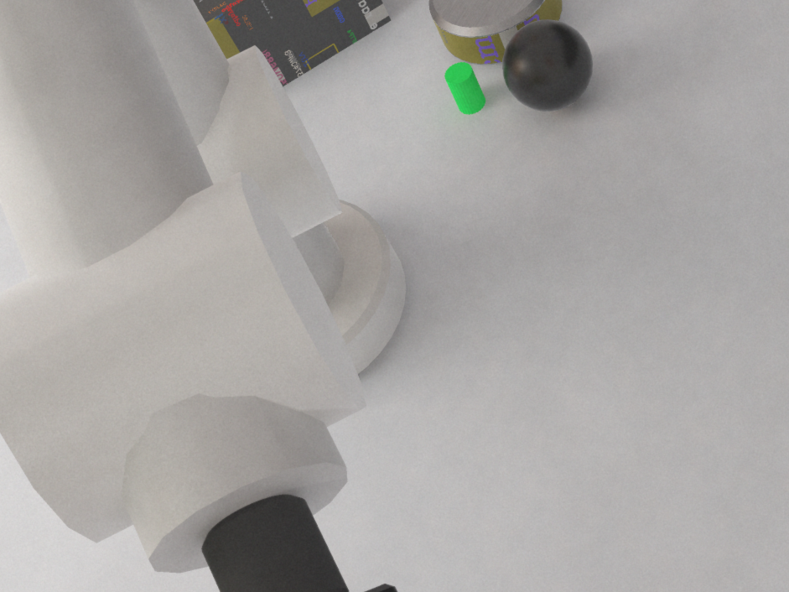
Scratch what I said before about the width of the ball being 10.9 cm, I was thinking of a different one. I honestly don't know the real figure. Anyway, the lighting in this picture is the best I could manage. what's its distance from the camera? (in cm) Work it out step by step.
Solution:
True size ~ 5.5 cm
Endpoints: (502, 65), (592, 65)
Size in pixels = 592 - 502 = 90 px
Focal length ~ 1460 px
Distance = focal length * true size / size in pixels = 1460 * 5.5 / 90 = 89.2 cm
